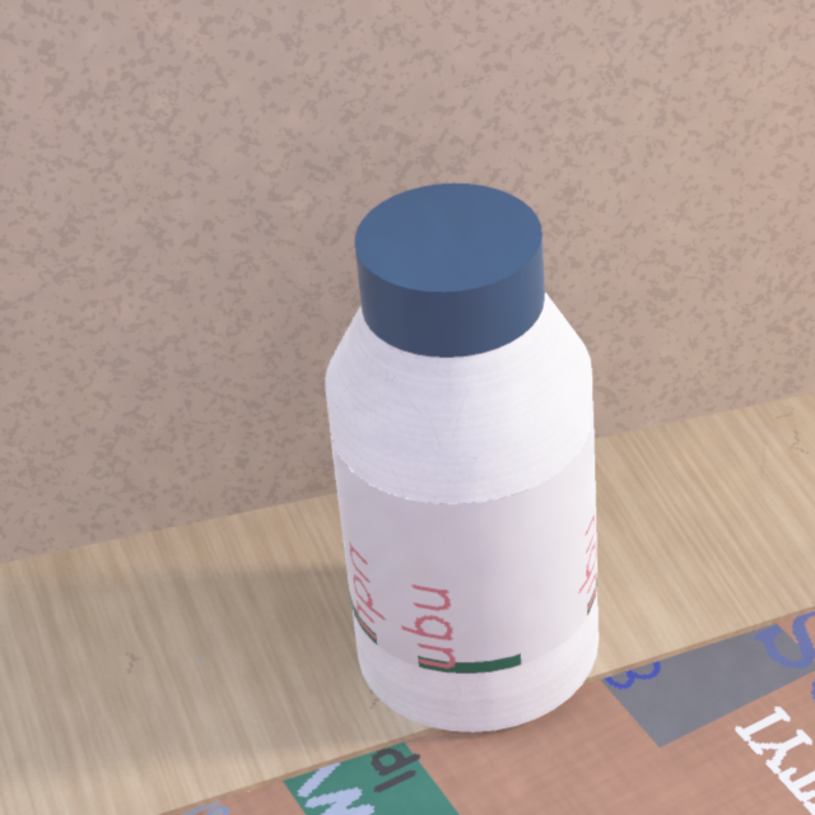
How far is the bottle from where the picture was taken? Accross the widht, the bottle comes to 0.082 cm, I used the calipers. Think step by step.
0.082 cm can't be right, so I'll go by the picture.
True size ≈ 4.3 cm
Edges: (333, 462), (593, 452)
Apparent size = √((593 − 333)² + (462 − 452)²) = 260 px
Focal length ≈ 2260 px
Depth = focal length × true size ÷ apparent size = 2260 × 4.3 ÷ 260 = 37.4 cm
